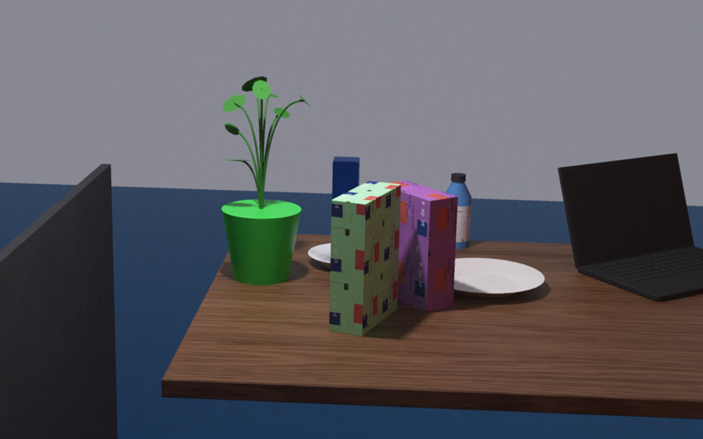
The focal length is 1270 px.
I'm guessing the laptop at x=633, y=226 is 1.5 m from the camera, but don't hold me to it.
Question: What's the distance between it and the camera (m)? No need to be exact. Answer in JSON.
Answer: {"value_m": 2.5}

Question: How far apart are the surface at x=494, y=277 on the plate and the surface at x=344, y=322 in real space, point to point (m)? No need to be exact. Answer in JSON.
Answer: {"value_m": 0.4}

